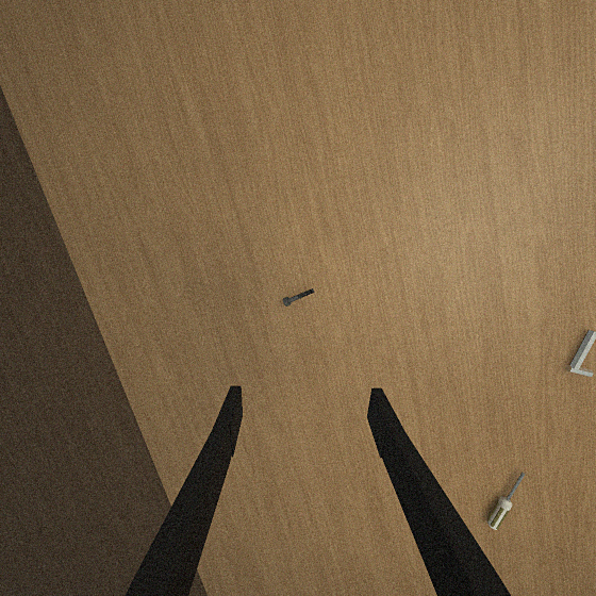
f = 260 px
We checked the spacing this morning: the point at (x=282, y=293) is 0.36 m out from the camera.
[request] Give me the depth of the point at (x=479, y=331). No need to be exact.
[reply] The z-distance from the camera to the point at (x=479, y=331) is 0.31 m.
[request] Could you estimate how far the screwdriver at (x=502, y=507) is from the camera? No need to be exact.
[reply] In camera coordinates, the screwdriver at (x=502, y=507) has a depth of 0.35 m.
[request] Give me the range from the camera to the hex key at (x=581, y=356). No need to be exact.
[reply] Seen from the camera, the hex key at (x=581, y=356) lies at a depth of 0.29 m.
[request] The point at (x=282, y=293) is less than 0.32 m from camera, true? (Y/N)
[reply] N
